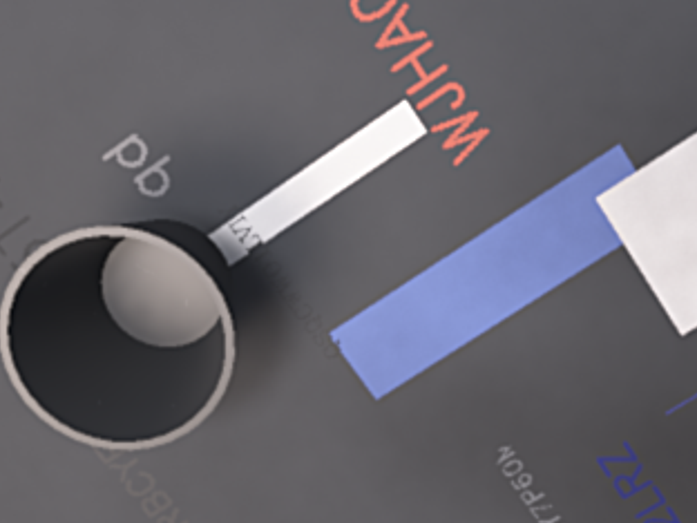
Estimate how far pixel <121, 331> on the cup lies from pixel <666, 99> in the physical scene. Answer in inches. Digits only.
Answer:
10
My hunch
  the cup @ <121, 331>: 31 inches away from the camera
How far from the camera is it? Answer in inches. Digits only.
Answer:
17
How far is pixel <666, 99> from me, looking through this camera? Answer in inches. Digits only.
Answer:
15
